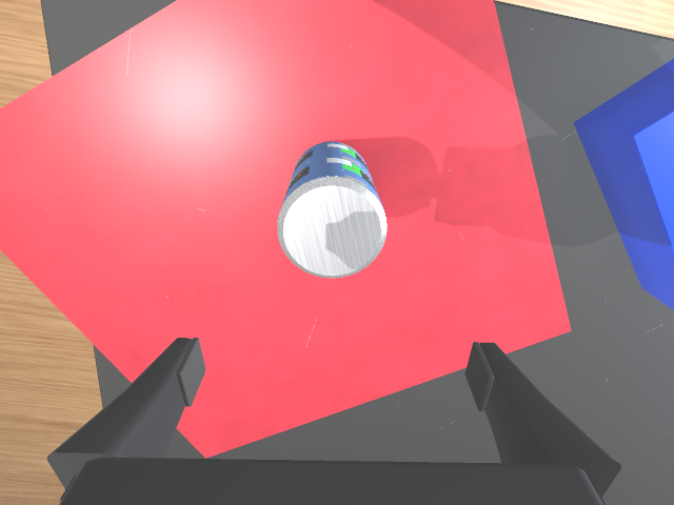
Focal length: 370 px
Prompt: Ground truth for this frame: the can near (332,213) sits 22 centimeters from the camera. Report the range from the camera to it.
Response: The camera is 22 centimeters from the can near (332,213).

